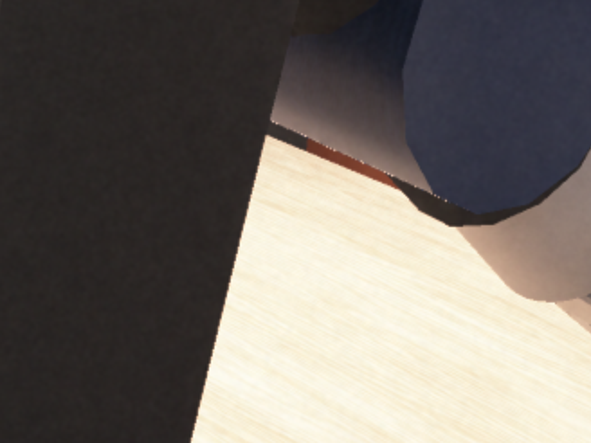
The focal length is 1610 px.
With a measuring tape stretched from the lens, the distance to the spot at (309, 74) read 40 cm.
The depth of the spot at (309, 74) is 40 cm.
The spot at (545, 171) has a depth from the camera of 41.5 cm.
